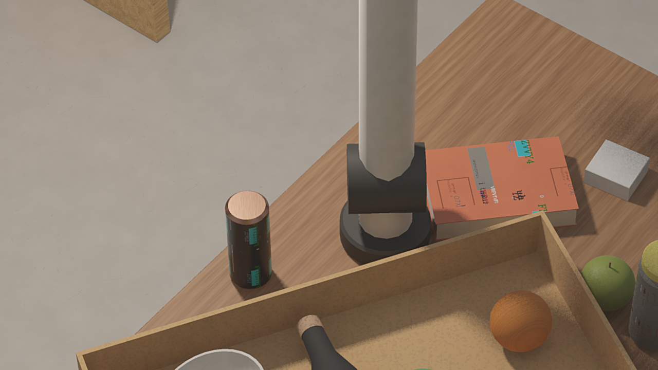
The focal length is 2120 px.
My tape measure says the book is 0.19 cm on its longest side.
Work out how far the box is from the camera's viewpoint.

2.73m

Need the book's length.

Roughly 0.19m. The 0.19 cm figure must have the wrong number or unit.

